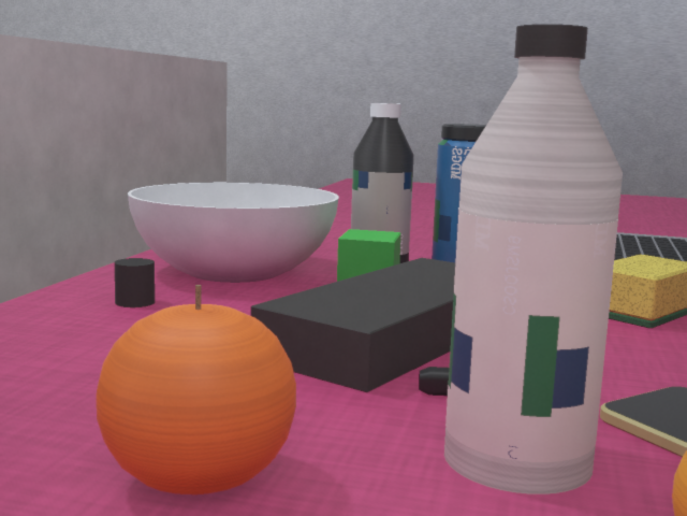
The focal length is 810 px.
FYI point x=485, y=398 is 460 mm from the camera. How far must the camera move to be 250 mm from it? 210 mm
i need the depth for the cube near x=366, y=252 approx. 899 mm
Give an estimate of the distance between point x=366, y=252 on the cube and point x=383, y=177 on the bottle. approx. 151 mm
